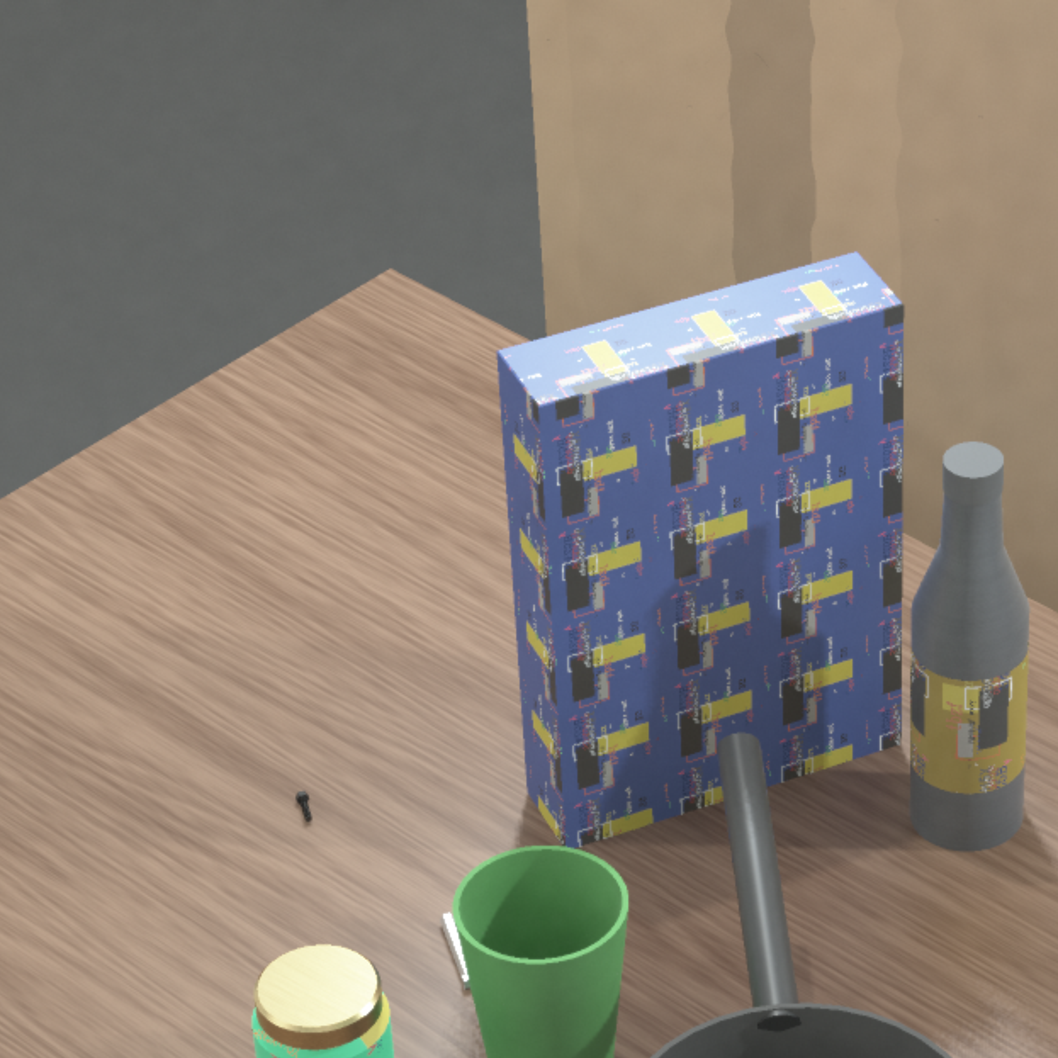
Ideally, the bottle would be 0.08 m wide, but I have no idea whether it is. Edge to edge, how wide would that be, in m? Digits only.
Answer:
0.06
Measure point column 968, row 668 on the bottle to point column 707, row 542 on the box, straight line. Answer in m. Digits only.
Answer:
0.15
